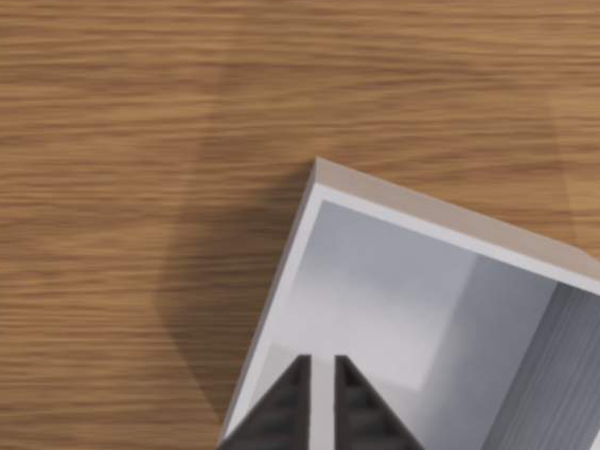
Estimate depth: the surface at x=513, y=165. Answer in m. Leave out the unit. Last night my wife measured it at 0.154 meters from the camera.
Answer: 0.154
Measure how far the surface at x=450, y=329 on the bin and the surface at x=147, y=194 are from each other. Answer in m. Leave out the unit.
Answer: 0.088
